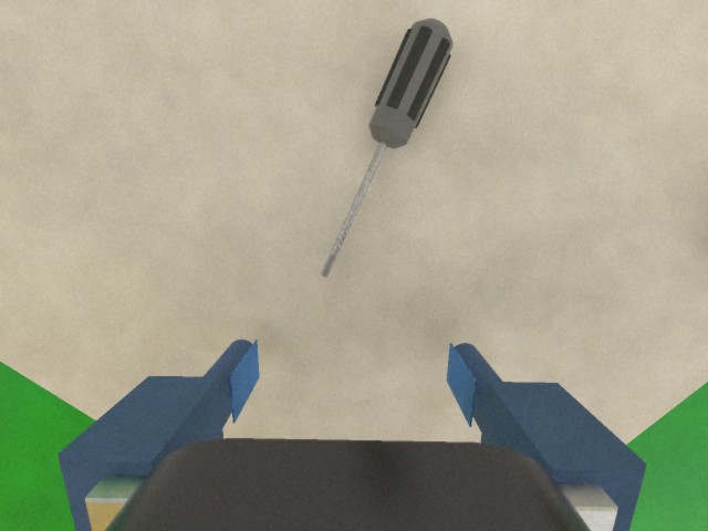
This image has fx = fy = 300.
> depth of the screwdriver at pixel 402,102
103 mm
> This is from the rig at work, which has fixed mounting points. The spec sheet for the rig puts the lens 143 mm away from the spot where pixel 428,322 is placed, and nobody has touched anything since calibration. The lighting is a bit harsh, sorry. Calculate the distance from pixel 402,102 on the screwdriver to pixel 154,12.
100 mm
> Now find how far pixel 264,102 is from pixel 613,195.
153 mm
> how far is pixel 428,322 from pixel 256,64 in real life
132 mm
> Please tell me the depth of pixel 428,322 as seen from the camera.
143 mm
